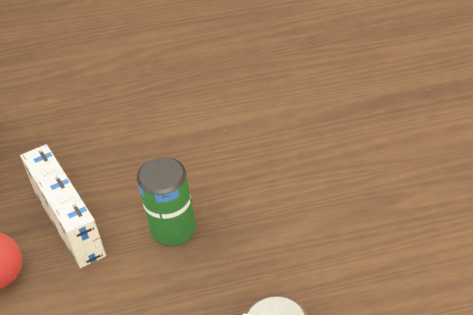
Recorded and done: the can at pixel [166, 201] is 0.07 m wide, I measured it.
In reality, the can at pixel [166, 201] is 0.07 m wide.
